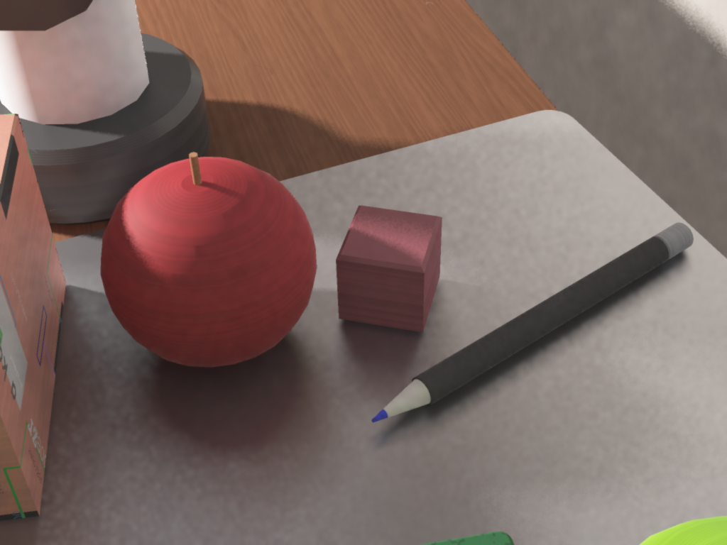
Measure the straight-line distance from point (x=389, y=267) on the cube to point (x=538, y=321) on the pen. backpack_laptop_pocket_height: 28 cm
5.3 cm
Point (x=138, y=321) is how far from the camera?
30.9 cm
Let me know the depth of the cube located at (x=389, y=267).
33.2 cm
